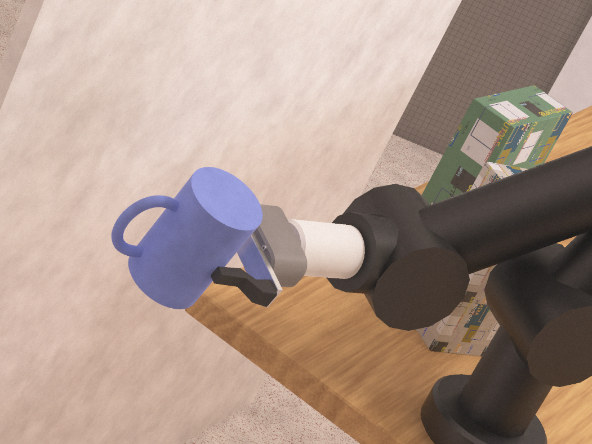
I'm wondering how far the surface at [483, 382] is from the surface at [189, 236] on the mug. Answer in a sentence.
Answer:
The segment joining the surface at [189, 236] on the mug and the surface at [483, 382] has a length of 0.4 m.
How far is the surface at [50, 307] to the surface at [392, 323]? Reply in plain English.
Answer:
Straight-line distance, the surface at [50, 307] to the surface at [392, 323]: 0.7 m.
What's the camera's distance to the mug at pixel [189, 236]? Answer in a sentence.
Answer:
The camera sees the mug at pixel [189, 236] at a depth of 1.5 m.
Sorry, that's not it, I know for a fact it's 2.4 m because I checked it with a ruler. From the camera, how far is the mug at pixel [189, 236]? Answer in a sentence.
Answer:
The camera sees the mug at pixel [189, 236] at a depth of 2.4 m.
